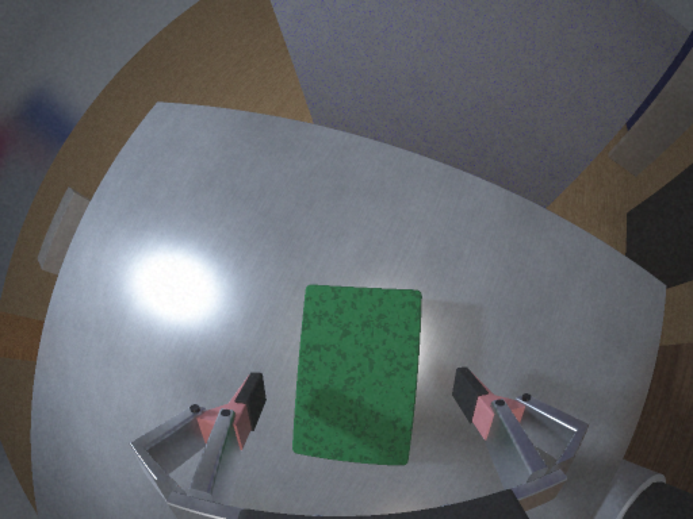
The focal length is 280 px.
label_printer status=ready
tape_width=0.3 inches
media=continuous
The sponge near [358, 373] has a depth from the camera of 6 inches.
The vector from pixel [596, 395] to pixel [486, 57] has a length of 20 inches.
